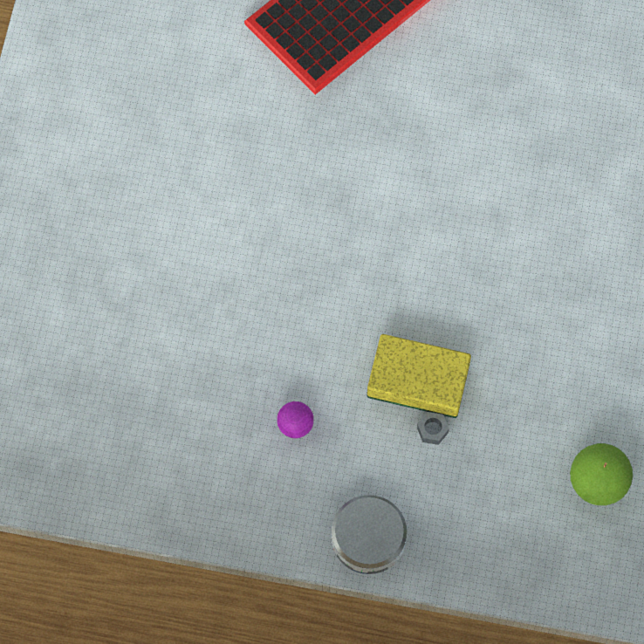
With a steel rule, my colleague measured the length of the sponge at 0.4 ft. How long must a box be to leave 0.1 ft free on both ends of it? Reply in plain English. That would be 0.6 ft.
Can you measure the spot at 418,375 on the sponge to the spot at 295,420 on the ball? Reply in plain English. 0.6 ft
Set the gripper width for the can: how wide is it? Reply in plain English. 0.3 ft wide.
